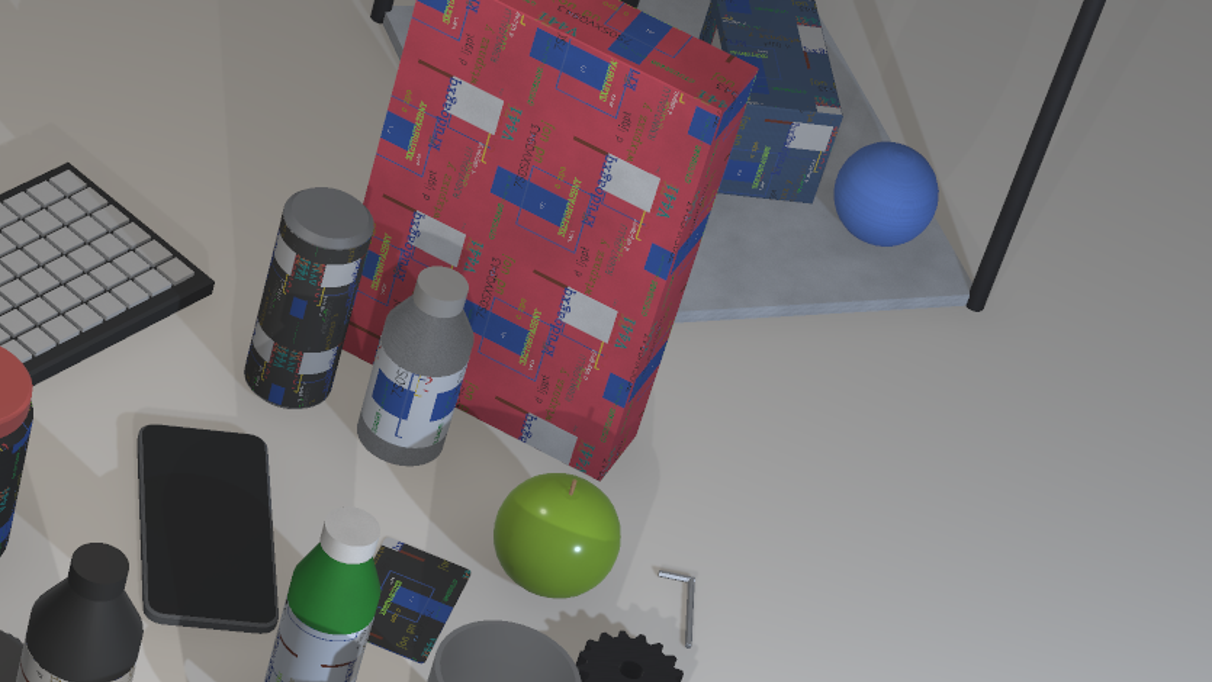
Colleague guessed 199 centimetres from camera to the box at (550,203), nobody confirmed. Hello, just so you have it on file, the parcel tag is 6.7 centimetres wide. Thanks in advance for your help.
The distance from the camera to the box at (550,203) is 248 centimetres.
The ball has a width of 7 centimetres.
